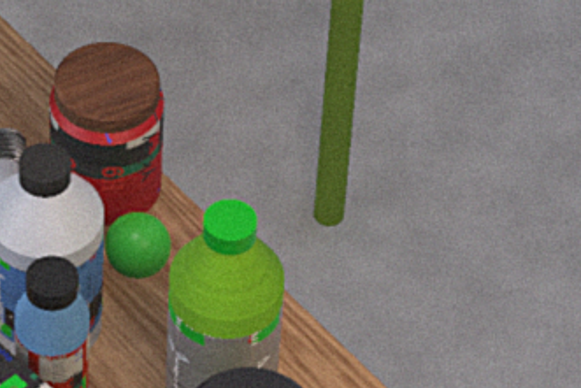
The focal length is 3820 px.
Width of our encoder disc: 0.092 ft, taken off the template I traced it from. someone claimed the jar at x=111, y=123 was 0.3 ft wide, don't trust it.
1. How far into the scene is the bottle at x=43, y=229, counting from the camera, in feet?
7.1 ft
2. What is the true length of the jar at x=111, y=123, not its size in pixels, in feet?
0.4 ft
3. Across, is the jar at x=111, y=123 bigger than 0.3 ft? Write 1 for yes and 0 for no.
0
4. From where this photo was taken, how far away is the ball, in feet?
7.4 ft
